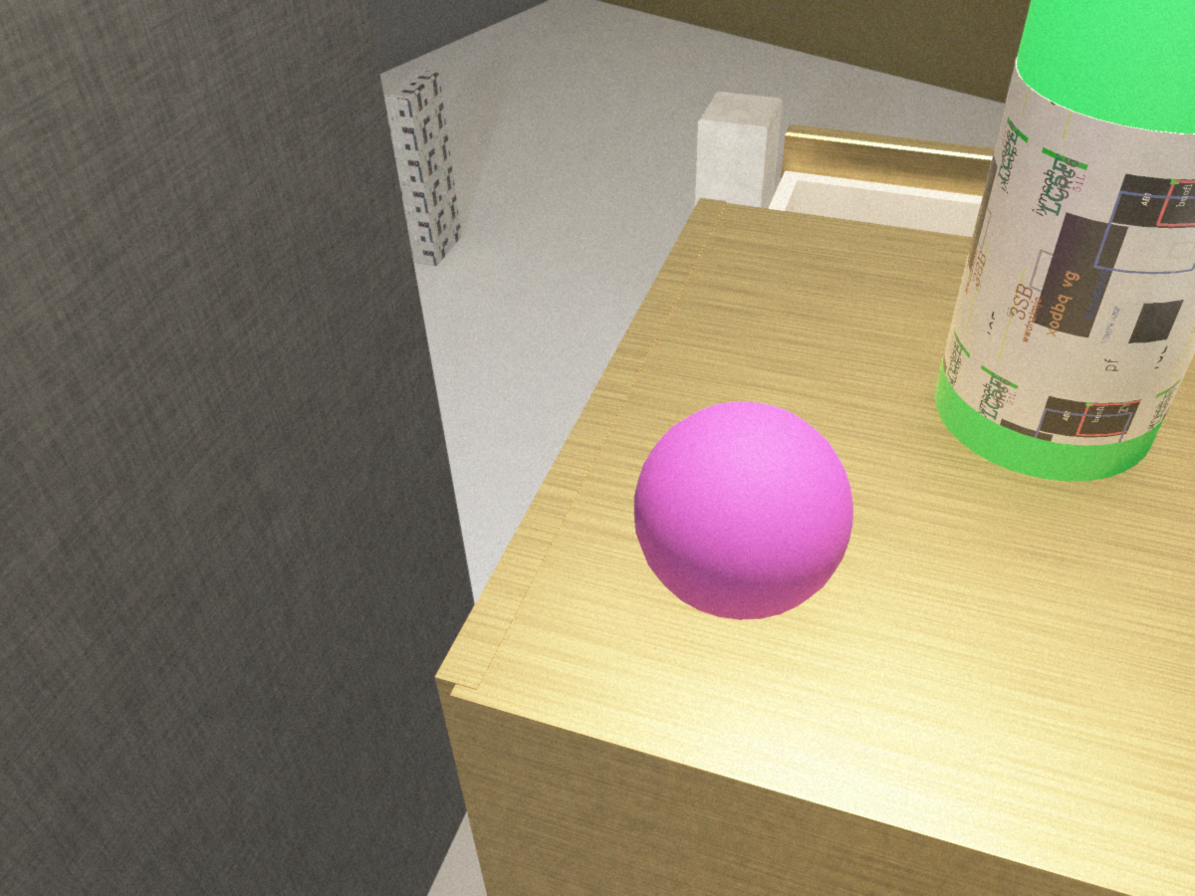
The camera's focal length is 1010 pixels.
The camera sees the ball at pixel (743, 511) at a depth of 237 mm.
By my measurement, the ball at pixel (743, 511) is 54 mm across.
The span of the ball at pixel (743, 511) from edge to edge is 54 mm.
